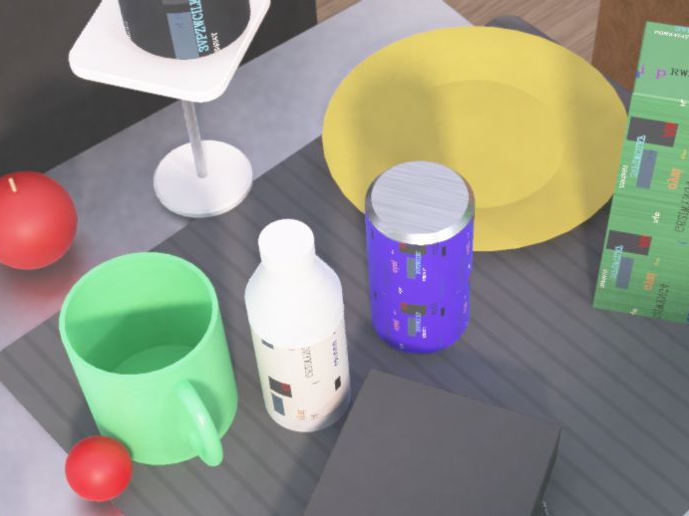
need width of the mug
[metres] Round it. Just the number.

0.09

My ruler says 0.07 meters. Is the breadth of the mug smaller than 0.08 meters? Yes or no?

yes

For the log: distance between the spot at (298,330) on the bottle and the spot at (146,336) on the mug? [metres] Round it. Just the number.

0.12

